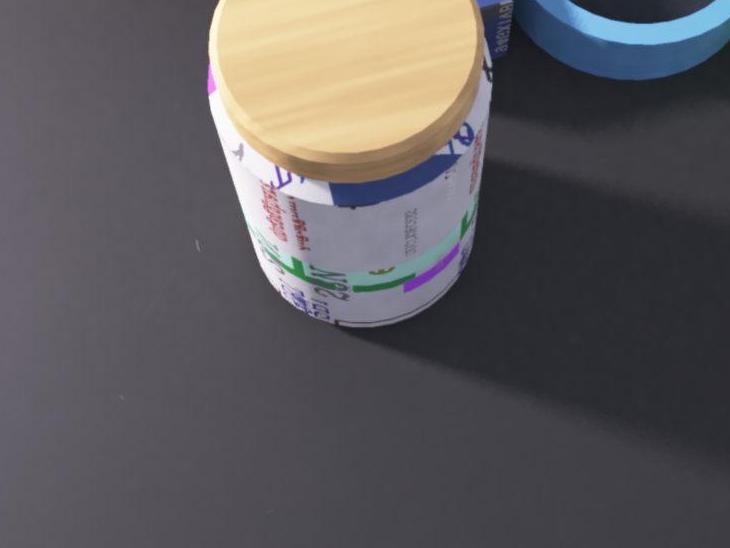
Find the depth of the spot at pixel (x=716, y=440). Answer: around 40 cm
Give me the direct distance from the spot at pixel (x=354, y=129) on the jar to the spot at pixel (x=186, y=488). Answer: around 15 cm
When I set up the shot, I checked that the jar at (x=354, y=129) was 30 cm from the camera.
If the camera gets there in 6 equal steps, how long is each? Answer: 5 cm
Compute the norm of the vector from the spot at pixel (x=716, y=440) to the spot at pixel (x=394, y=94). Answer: around 17 cm
